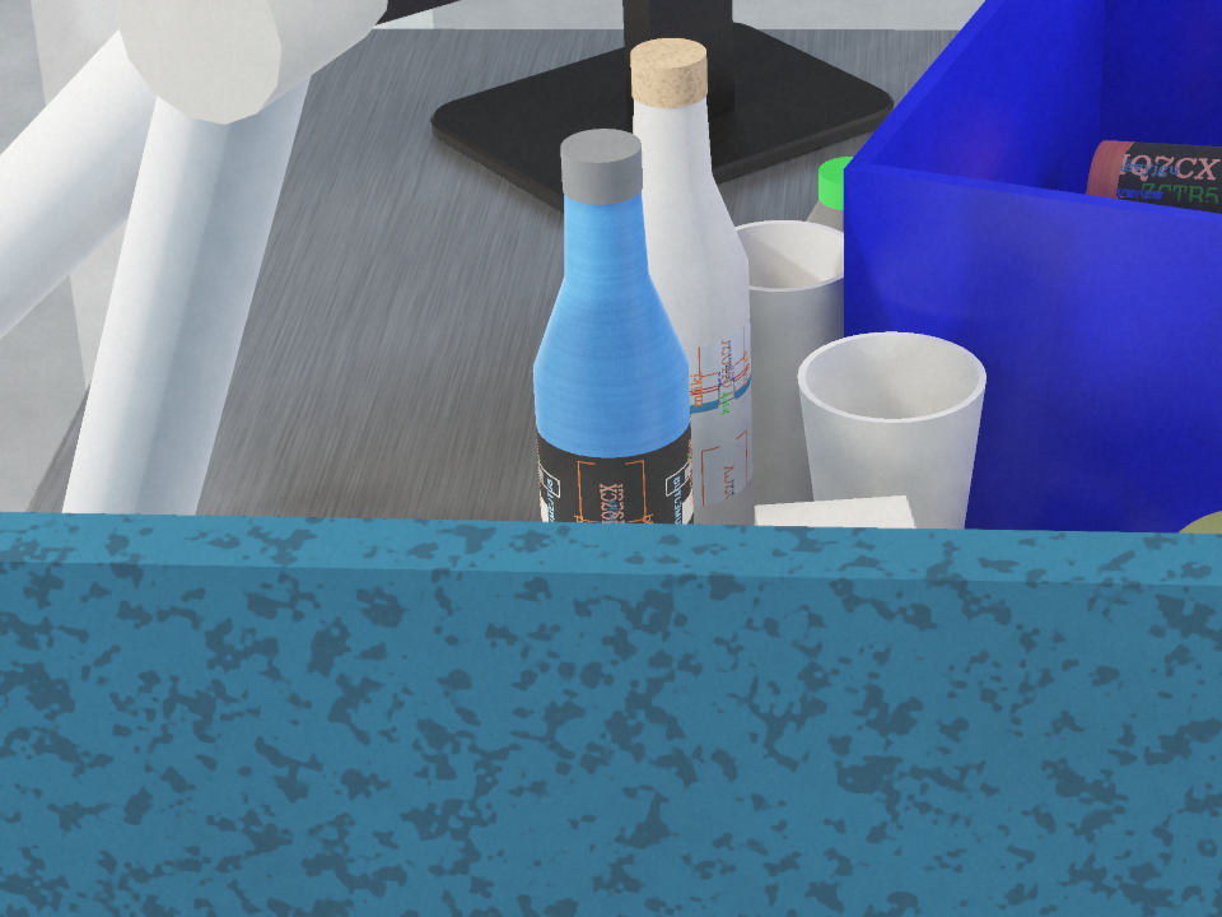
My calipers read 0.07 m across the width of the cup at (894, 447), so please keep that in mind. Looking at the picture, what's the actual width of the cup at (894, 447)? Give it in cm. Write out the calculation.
Real size ≈ 7.0 cm (given)
Answer: 7.0 cm
